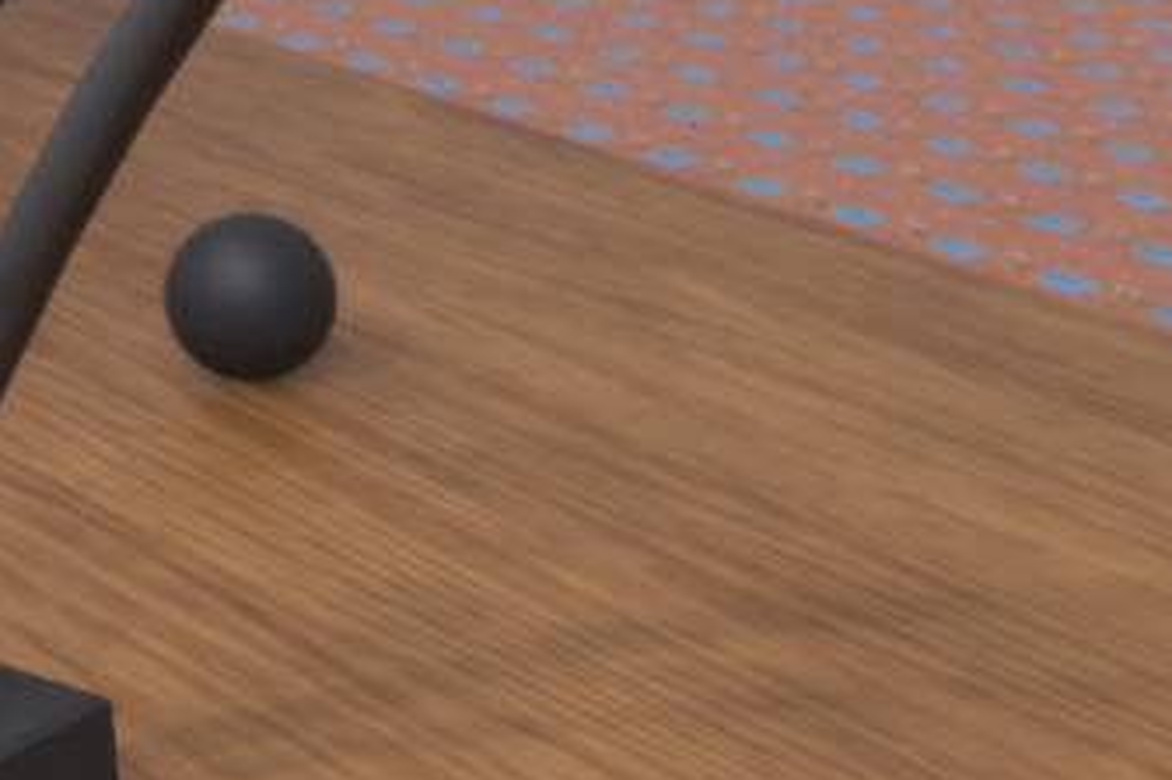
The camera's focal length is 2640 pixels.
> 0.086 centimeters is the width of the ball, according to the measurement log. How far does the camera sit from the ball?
76.3 centimeters
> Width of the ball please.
That 0.086 centimeters doesn't fit this picture. I'd estimate 4.8 centimeters.
